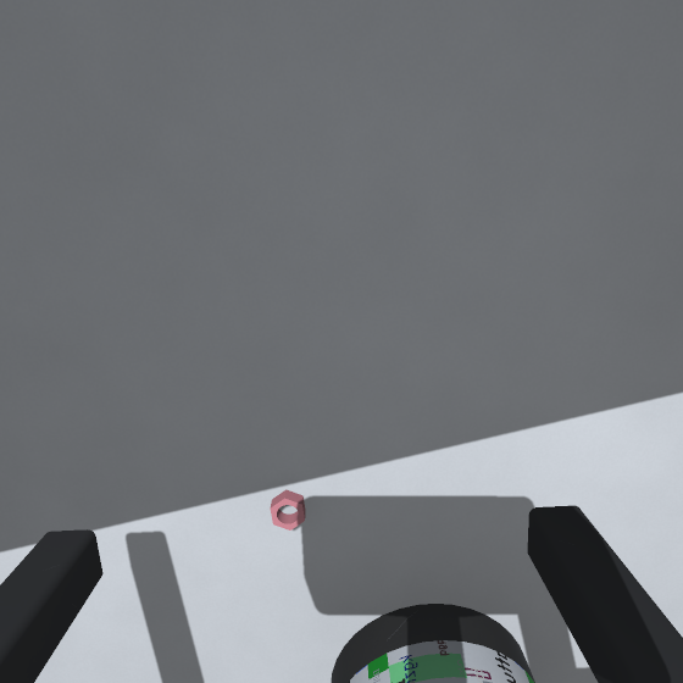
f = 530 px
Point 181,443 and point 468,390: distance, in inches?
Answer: 3.4
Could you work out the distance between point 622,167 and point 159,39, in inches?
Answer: 4.7
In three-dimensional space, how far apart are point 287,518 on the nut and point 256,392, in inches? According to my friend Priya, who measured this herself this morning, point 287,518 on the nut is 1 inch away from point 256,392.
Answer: 1
